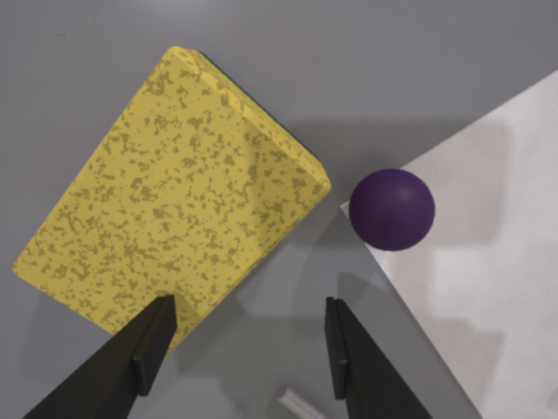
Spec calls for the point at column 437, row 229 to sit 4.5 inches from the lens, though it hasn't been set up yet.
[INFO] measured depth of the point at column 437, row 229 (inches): 5.5
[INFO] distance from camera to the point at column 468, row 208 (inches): 5.4
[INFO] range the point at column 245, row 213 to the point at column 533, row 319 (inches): 5.4
